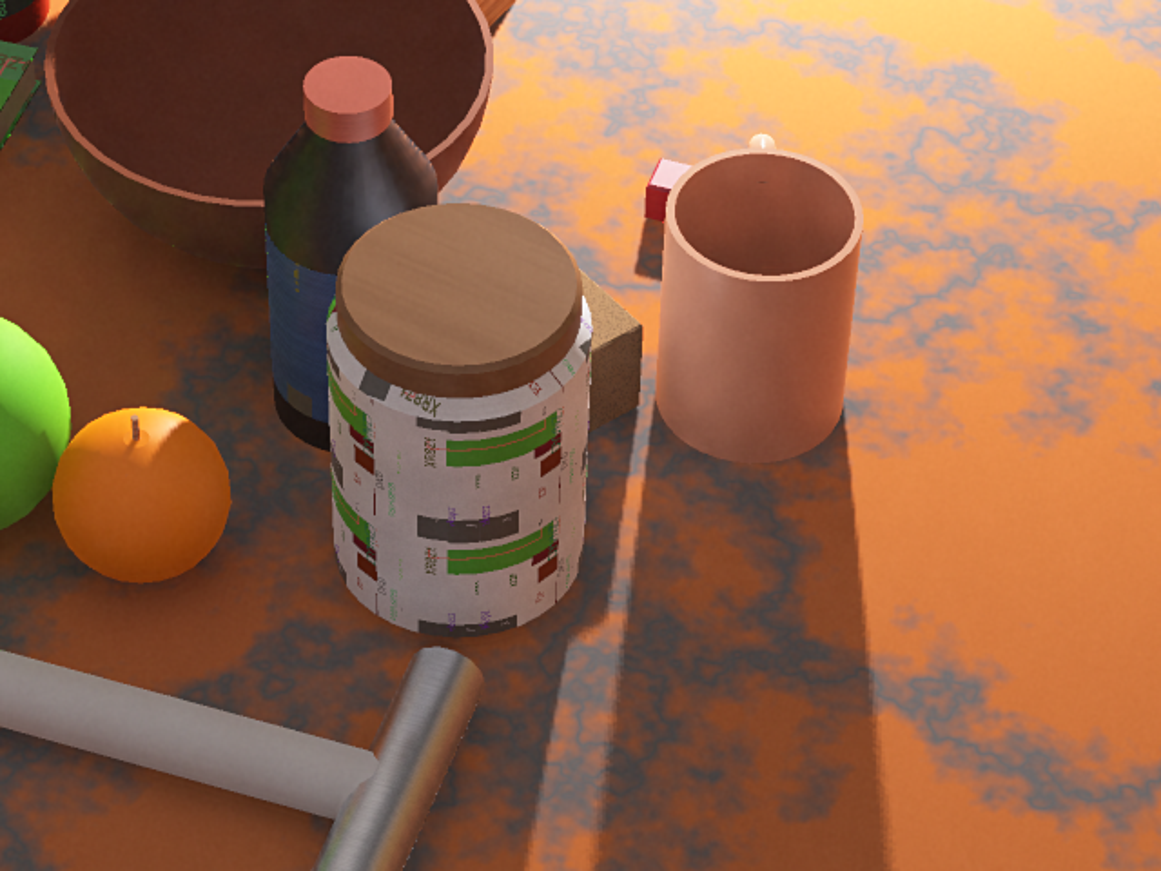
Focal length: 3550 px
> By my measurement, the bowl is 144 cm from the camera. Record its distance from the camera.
144 cm
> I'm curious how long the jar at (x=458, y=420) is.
~15.3 cm
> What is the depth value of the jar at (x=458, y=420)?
~116.9 cm
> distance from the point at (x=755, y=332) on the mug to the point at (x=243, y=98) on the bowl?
~28.1 cm
